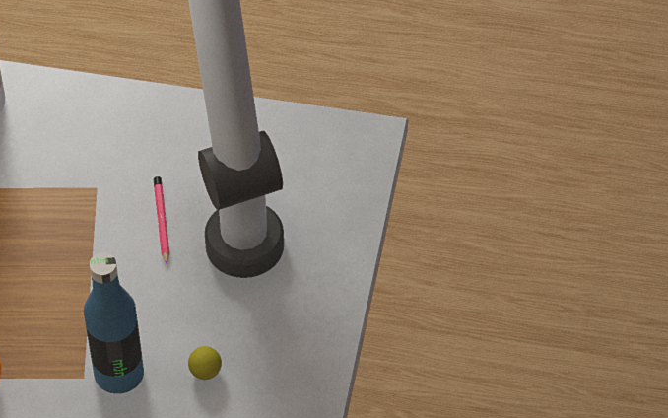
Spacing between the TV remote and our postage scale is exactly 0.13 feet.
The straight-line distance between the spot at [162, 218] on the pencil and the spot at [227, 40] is 1.2 feet.
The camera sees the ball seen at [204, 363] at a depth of 9.2 feet.
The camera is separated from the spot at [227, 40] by 8.7 feet.
